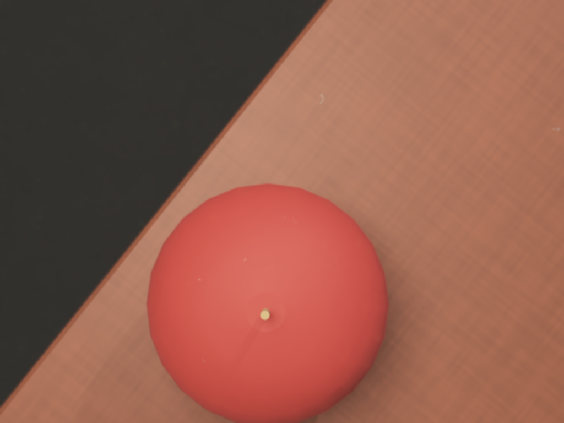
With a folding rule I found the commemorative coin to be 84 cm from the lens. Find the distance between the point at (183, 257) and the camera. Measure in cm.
25.8 cm
